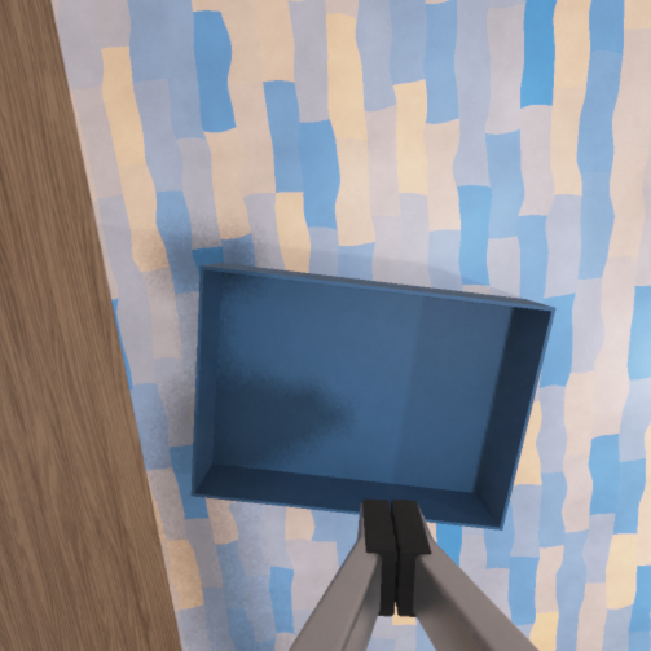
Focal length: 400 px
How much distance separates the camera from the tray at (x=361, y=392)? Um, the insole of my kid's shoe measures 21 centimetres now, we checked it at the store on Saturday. 31.7 centimetres.
